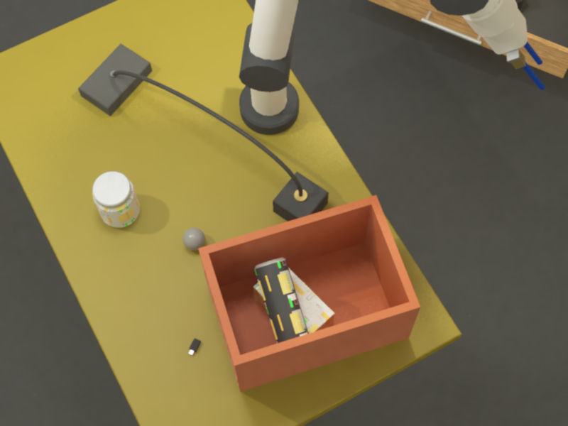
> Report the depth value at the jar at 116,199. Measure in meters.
1.7
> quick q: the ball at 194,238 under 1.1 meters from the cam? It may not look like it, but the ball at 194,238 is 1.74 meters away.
no
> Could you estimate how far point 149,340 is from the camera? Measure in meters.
1.71
